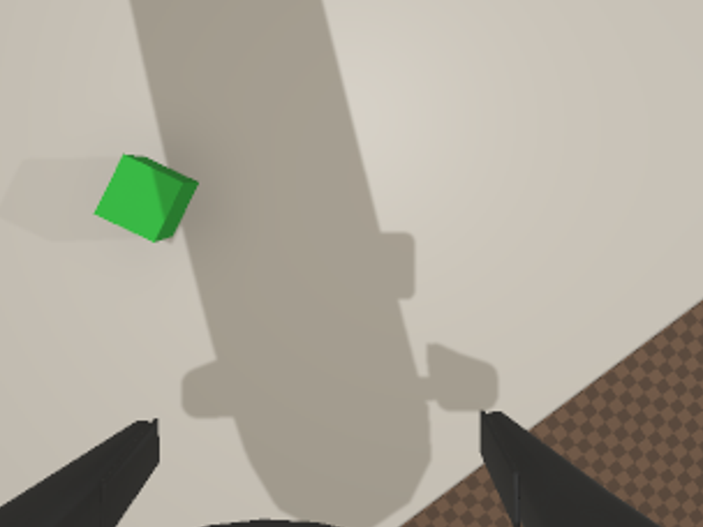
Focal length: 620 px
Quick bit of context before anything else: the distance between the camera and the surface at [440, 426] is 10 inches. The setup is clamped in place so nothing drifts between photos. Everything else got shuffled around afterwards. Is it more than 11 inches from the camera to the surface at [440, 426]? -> no
